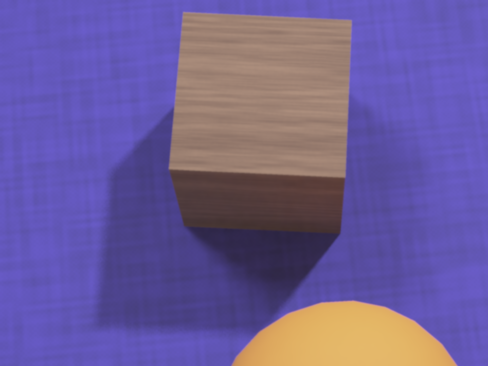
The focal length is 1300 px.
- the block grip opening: 47 millimeters
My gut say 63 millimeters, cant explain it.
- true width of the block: 47 millimeters
